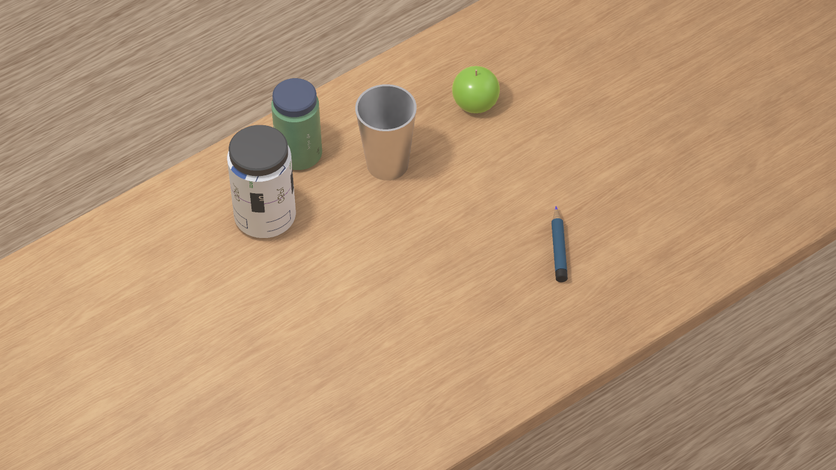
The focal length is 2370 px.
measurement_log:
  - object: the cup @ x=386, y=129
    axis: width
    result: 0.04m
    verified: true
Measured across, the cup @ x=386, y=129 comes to 0.04m.
